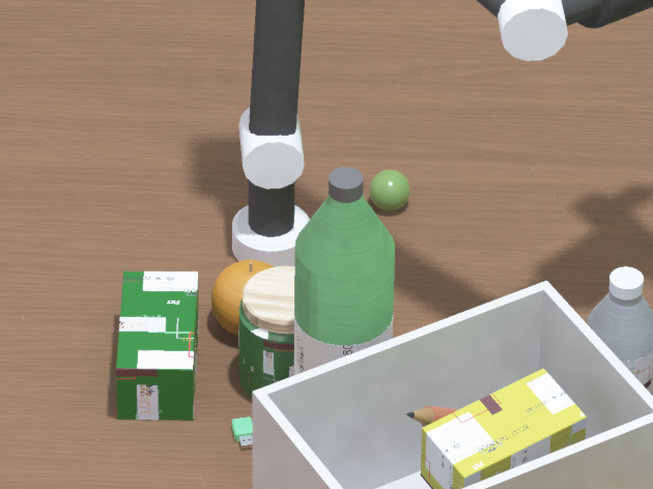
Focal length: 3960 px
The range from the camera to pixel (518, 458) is 3.42 meters.
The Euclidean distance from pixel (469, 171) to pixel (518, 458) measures 0.56 meters.
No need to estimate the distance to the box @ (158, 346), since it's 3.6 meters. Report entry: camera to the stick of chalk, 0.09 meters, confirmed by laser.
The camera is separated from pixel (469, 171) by 3.89 meters.
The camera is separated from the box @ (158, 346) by 3.6 meters.
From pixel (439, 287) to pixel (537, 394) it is 0.35 meters.
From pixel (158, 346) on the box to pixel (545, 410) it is 0.39 meters.
